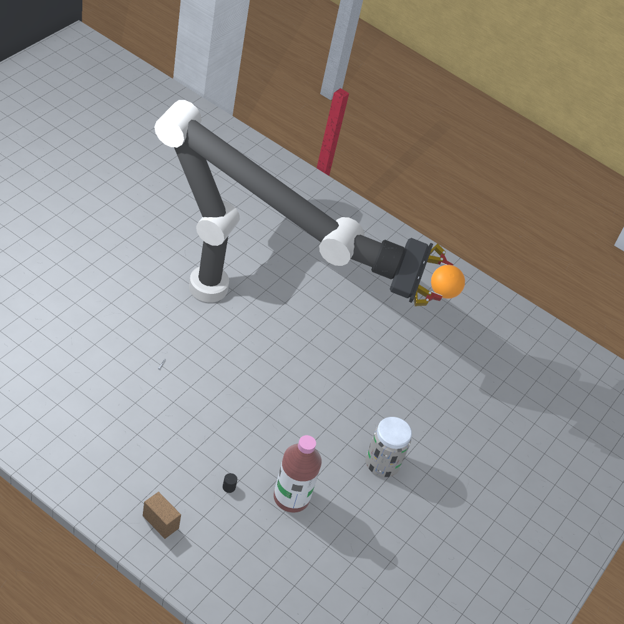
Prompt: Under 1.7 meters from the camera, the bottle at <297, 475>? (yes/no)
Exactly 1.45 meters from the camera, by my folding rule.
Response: yes

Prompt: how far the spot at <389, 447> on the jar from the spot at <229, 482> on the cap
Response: 0.22 meters

